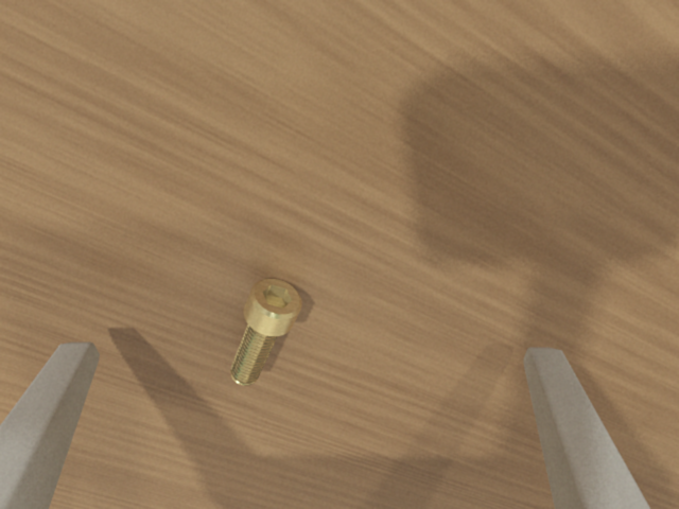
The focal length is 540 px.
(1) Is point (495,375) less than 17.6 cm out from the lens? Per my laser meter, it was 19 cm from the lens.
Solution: No
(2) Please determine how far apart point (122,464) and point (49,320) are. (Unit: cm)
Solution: It comes to 9.3 cm.
